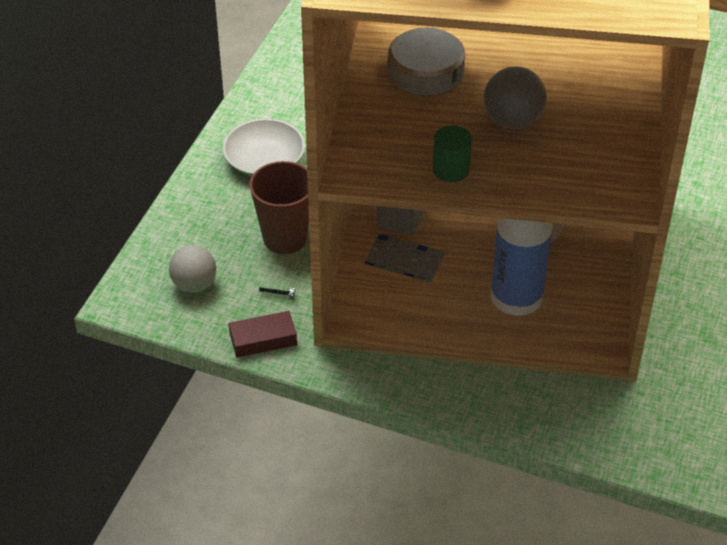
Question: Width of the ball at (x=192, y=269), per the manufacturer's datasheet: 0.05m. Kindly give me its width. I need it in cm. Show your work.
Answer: Actual span: about 5.0 cm (from the question)
There's nothing to calculate: the width is 5.0 cm.
